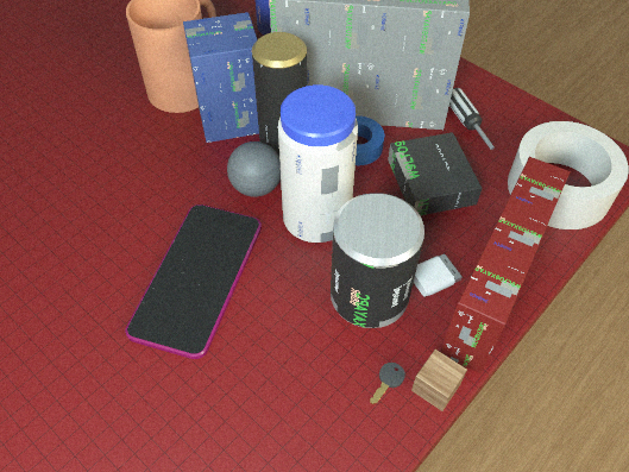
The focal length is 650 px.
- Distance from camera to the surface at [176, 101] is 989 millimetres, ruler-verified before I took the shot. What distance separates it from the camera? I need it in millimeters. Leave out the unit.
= 989
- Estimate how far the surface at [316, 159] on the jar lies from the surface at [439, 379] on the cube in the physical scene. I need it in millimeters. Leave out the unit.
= 277
